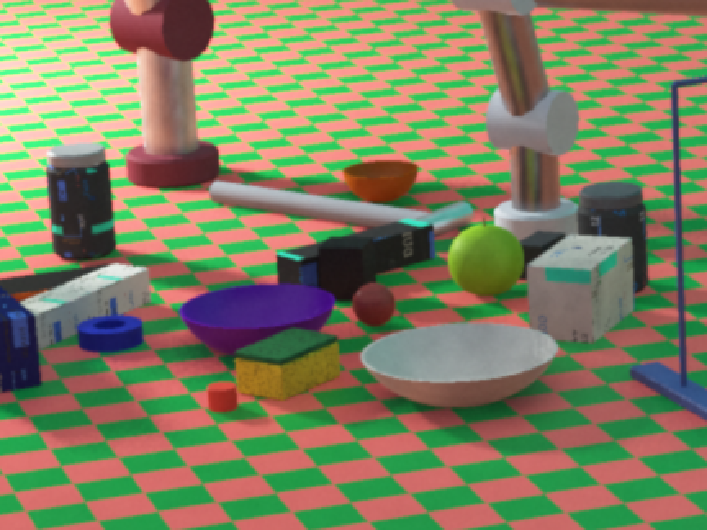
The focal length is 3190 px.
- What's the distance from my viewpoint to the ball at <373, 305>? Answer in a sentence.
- It's about 3.13 m away.
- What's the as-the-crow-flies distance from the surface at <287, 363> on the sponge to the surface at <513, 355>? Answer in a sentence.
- It comes to 0.21 m.
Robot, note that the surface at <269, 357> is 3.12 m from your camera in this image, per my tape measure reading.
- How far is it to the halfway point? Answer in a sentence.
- Going by the figure you gave, it's 1.56 m.
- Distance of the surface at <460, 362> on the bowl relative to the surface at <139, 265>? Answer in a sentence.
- It comes to 0.59 m.
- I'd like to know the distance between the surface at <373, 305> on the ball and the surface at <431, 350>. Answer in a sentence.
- It comes to 0.16 m.
